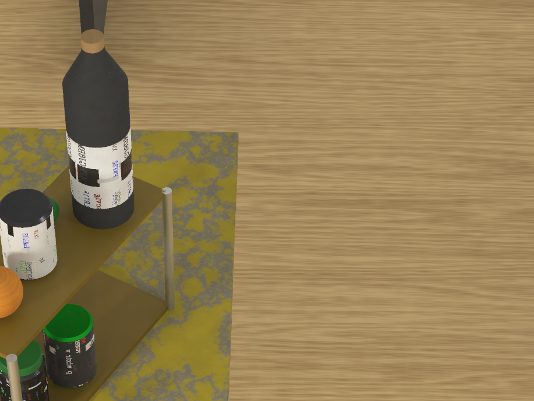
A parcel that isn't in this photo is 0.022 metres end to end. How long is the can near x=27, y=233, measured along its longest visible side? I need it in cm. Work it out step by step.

Distance ≈ 244.0 cm
Edges: (22, 188), (33, 279)
Span in the image = sqrt((33 - 22)^2 + (279 - 188)^2) = 92 px
Focal length ≈ 1800 px
Actual span = distance * span in the image / focal length = 244.0 * 92 / 1800 = 12.5 cm
